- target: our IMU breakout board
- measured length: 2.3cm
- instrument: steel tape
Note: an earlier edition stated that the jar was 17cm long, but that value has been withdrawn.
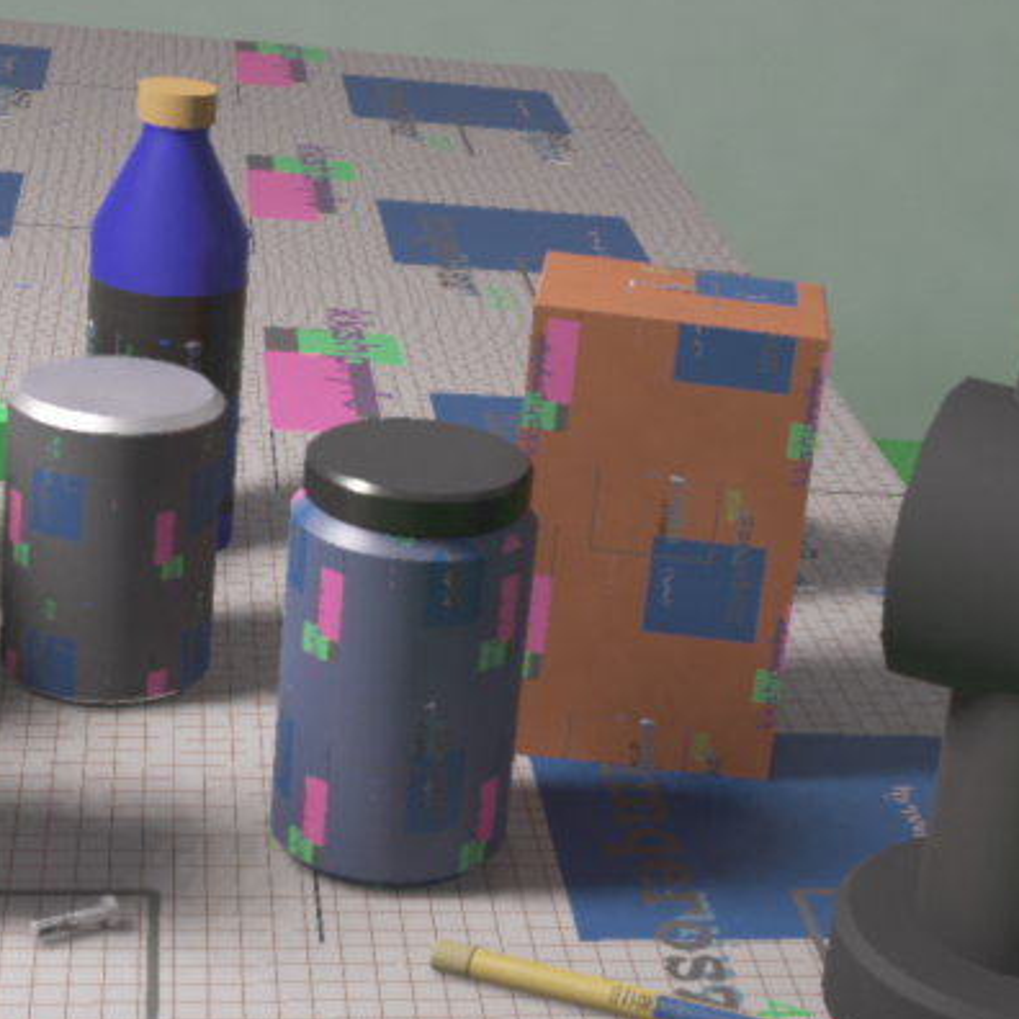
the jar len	14.8cm
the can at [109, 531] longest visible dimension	12.4cm
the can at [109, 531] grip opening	7.2cm
